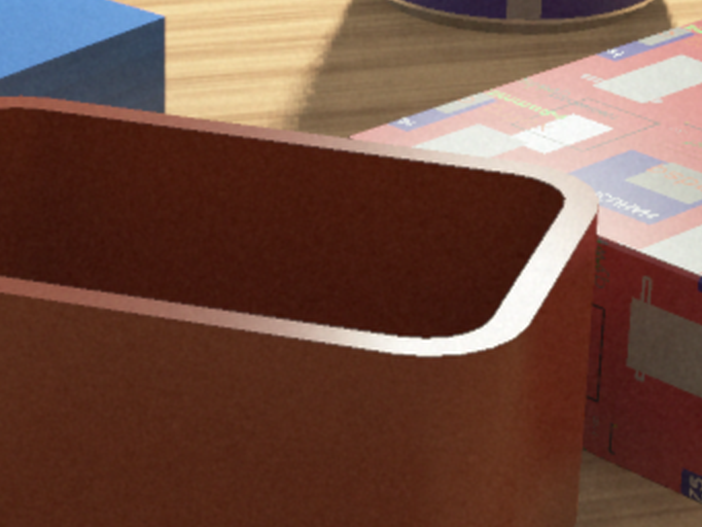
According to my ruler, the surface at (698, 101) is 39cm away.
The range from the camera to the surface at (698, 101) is 39cm.
